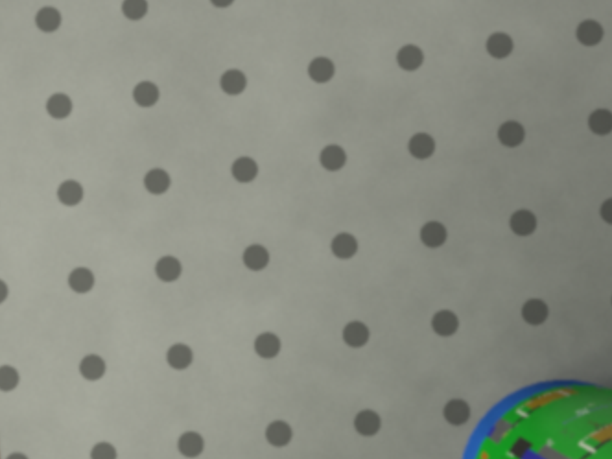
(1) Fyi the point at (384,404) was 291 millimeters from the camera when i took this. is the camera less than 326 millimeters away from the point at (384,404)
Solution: yep
